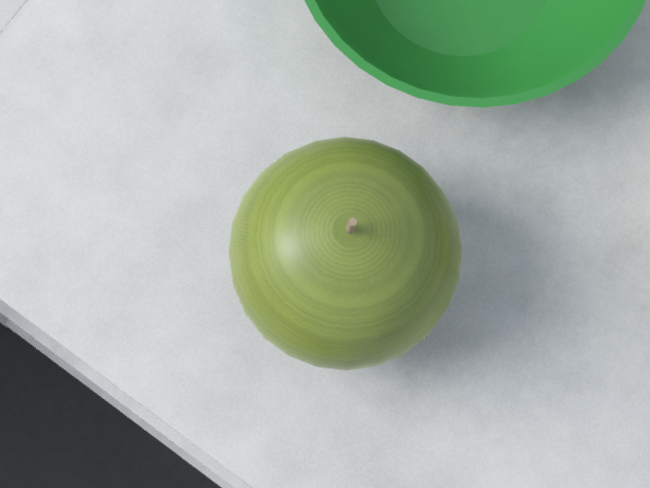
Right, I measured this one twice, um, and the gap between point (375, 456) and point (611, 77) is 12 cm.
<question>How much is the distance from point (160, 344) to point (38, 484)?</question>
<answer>Straight line: 22.8 cm.</answer>
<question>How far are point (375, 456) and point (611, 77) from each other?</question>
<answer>Using the given value, 12 cm.</answer>
